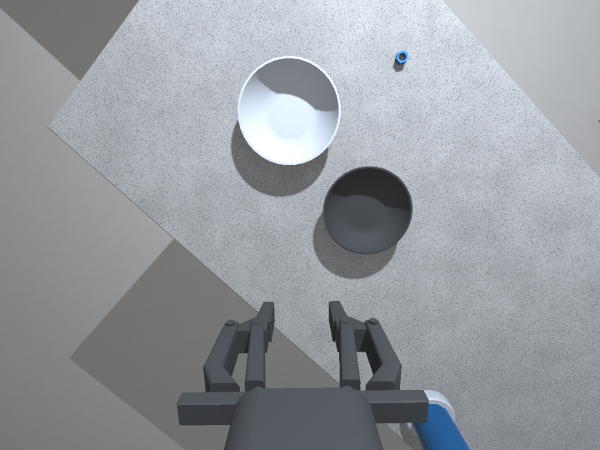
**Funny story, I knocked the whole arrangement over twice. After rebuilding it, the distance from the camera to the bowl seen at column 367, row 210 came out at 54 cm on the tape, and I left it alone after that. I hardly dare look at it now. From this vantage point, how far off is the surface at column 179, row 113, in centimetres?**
52.4 cm.

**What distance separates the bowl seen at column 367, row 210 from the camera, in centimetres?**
That's given as 54 cm.

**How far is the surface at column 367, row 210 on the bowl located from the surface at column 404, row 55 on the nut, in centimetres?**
I get 28.7 cm.

